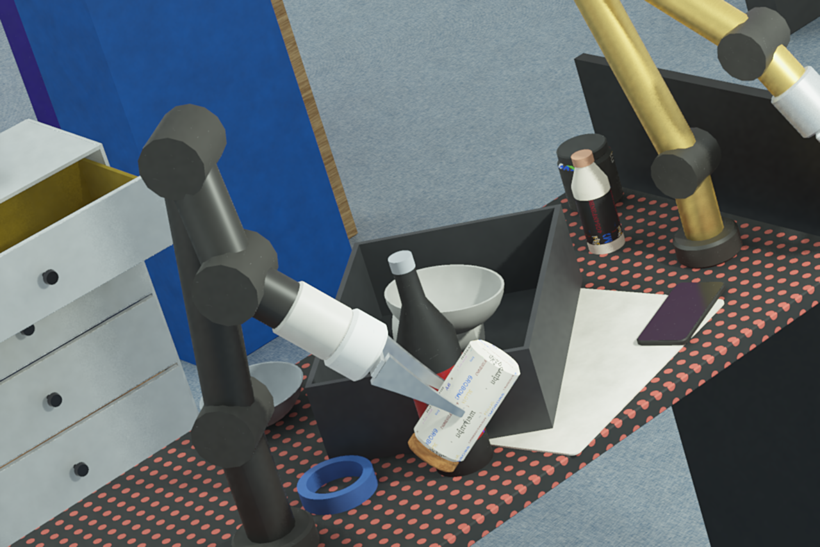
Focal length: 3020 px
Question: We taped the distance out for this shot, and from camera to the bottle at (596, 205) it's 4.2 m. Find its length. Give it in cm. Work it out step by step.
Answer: Depth = 420.0 cm (from the question)
Edge pixels: (580, 151), (609, 252)
Size in the image = √((609 - 580)² + (252 - 151)²) = 105 px
Real size = depth · size in the image / focal length = 420.0 · 105 / 3020 = 14.6 cm
